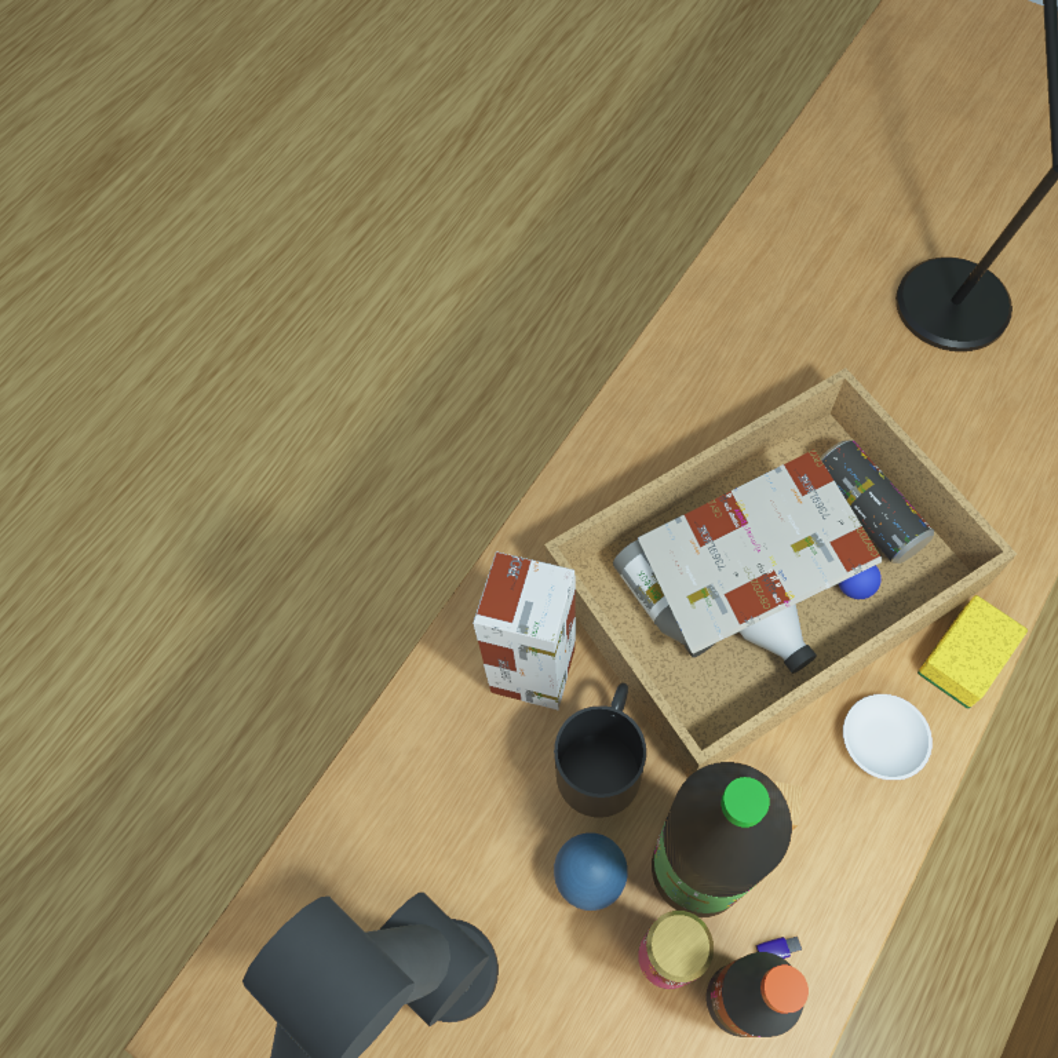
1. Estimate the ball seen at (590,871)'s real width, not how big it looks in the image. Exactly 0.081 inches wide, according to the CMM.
0.081 inches can't be right. It looks like about 2.5 inches.
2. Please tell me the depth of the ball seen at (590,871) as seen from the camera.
36.2 inches
